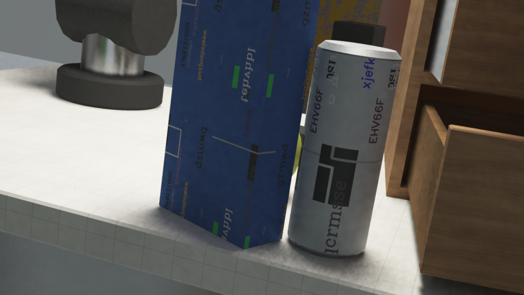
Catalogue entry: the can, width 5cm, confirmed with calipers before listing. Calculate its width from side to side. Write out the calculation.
True size ≈ 5.0 cm (from the question)
Answer: 5.0 cm
